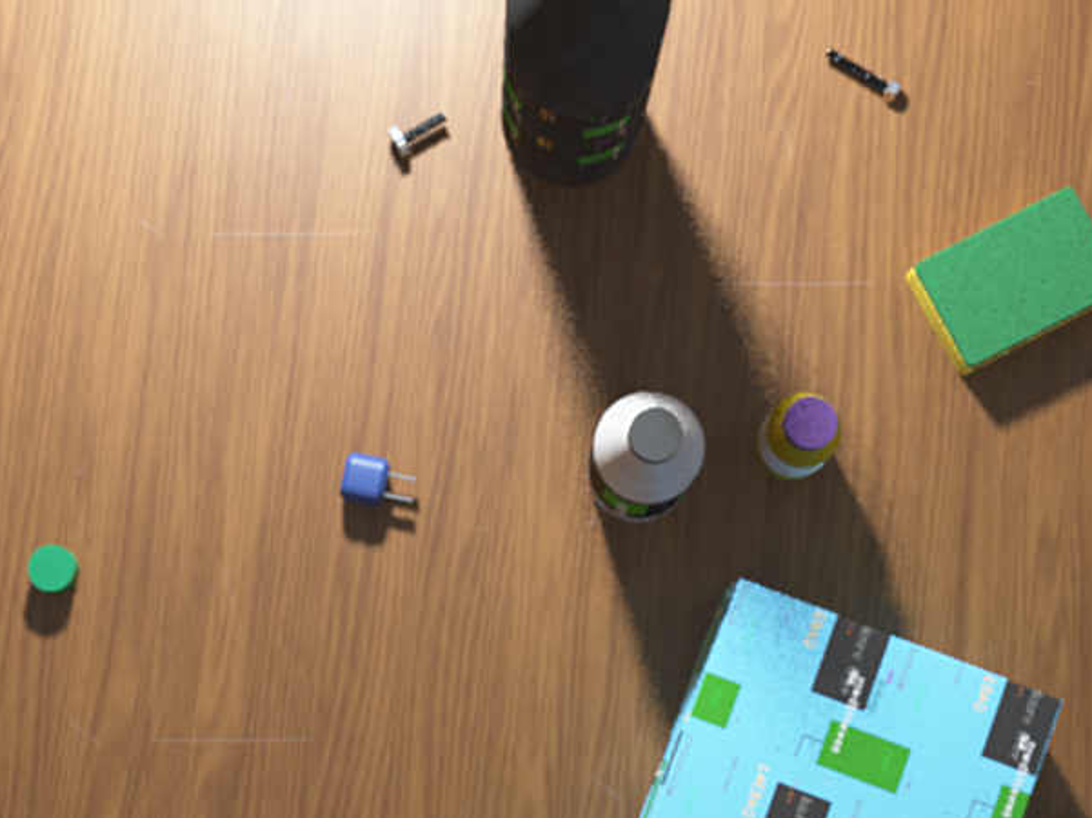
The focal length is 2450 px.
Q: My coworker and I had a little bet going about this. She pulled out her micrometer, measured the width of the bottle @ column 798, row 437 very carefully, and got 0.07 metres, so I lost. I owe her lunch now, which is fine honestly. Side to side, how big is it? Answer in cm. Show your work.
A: Real span: about 7.0 cm (from the question)
So the width is 7.0 cm.
